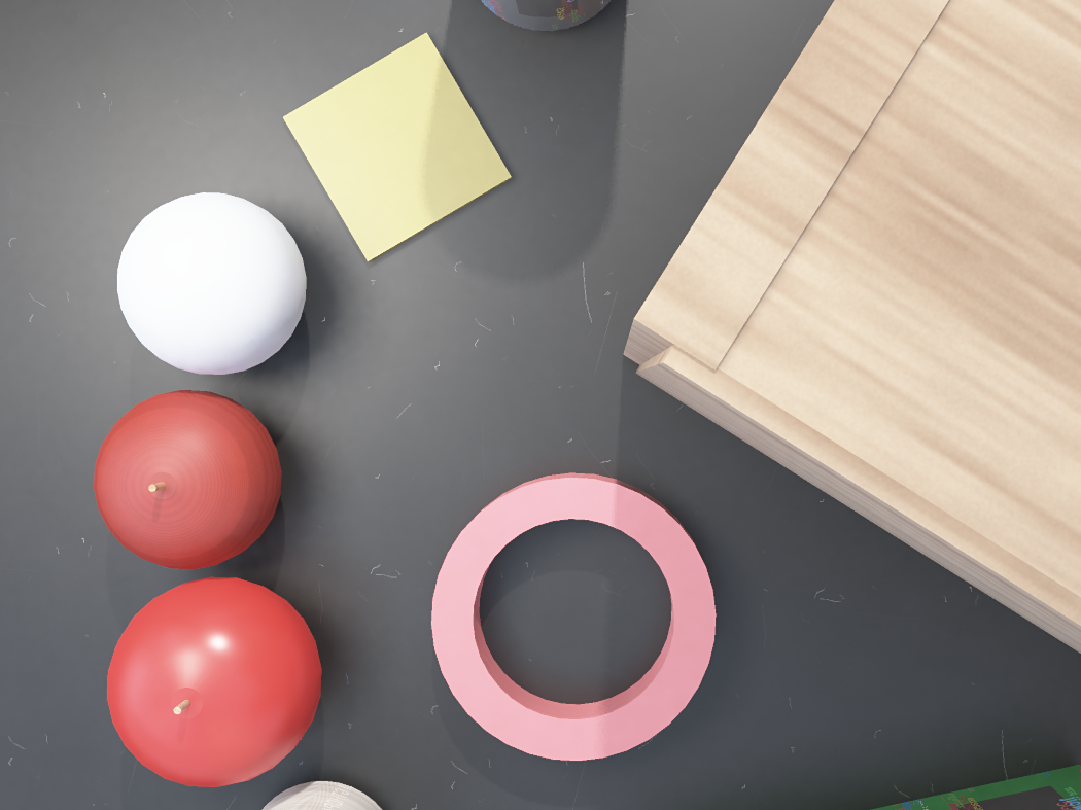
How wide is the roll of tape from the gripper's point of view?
roughly 10.7 centimeters

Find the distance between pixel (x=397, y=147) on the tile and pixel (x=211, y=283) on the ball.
Straight line: 10.1 centimeters.

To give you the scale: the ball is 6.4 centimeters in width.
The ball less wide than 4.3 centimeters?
no

